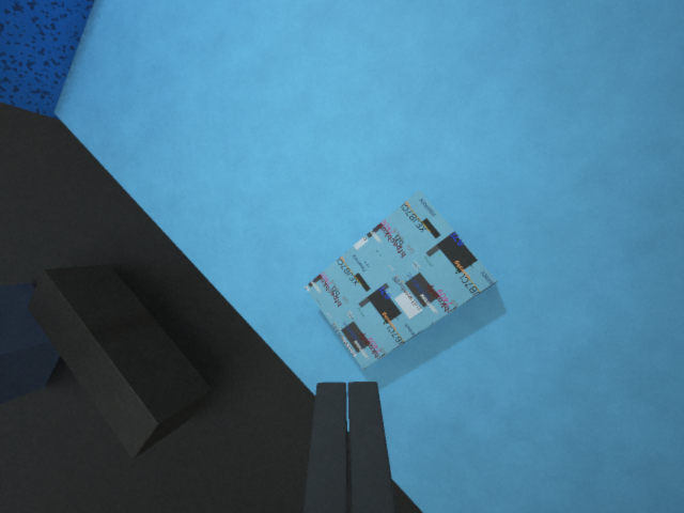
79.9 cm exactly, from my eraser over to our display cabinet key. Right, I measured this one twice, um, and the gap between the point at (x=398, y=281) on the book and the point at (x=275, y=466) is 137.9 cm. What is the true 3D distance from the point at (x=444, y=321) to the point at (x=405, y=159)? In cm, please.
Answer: ~23.1 cm.
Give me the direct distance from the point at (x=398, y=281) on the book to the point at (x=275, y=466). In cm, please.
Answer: 137.9 cm.
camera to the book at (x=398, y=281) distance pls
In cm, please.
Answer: ~38.5 cm.
